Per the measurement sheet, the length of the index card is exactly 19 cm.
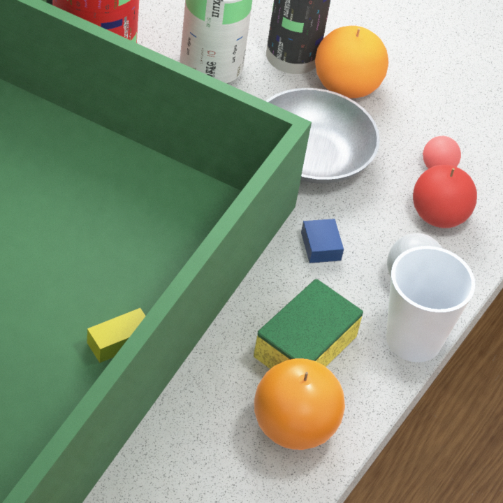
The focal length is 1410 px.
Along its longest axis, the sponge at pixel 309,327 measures 9 cm.
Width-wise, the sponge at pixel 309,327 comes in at 6 cm.
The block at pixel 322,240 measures 4 cm across.
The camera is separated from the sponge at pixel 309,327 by 128 cm.
